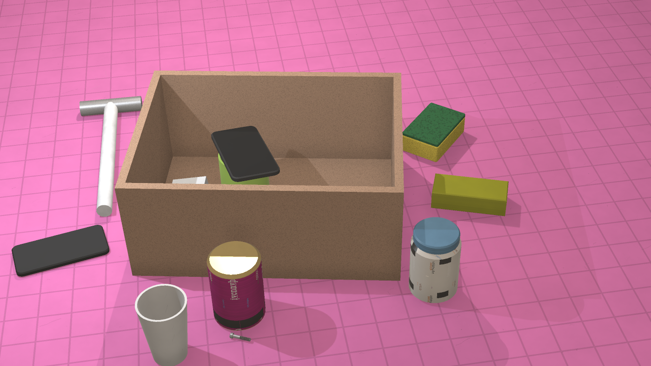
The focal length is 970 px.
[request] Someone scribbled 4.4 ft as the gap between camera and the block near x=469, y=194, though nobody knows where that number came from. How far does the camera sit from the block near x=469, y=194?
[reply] 5 ft
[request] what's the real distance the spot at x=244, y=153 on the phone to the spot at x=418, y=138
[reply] 1 ft
